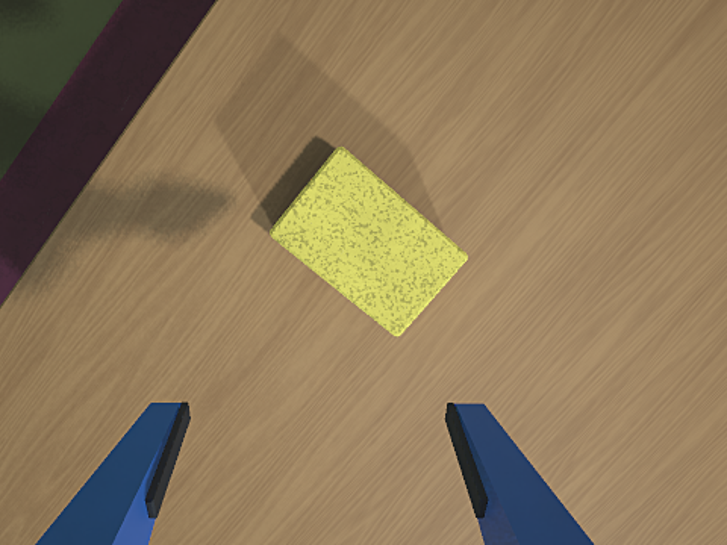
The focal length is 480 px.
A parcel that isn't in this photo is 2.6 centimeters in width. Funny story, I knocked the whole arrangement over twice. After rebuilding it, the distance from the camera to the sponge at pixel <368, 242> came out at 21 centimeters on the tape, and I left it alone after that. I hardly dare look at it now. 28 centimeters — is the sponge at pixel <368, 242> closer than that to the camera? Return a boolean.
true
